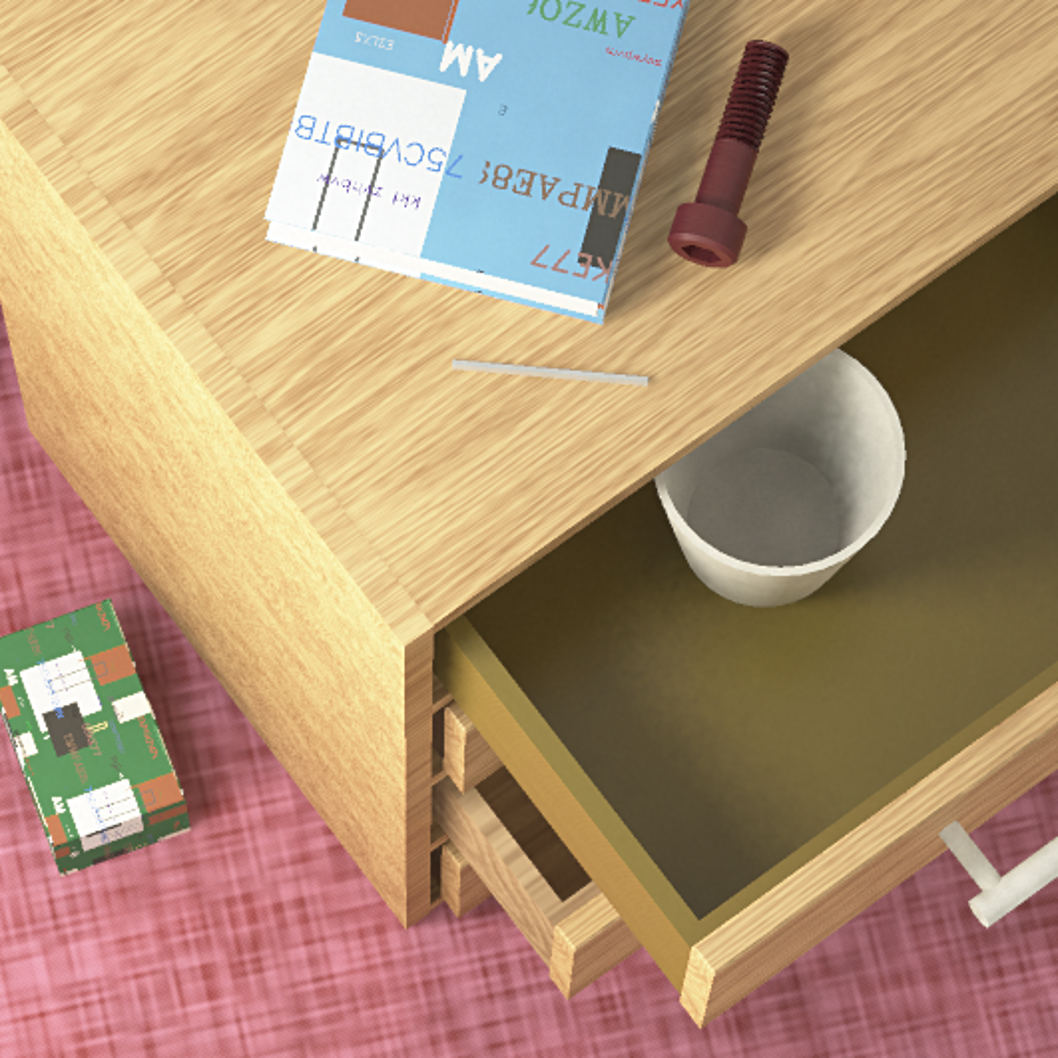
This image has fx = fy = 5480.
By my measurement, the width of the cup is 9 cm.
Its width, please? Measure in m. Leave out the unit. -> 0.09
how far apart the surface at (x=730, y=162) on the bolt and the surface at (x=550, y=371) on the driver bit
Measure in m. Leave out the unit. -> 0.1
